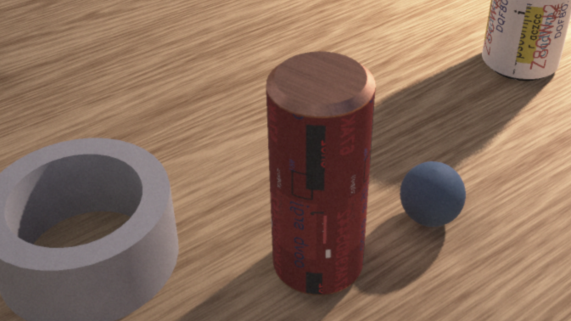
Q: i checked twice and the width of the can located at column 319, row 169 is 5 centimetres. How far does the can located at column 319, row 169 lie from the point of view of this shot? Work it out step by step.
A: Actual size = 5.0 cm (as stated)
Endpoints: (269, 170), (368, 176)
Size in pixels = sqrt((368 - 269)**2 + (176 - 170)**2) = 99 px
Focal length ~ 750 px
Depth = focal length * actual size / size in pixels = 750 * 5.0 / 99 = 37.9 cm
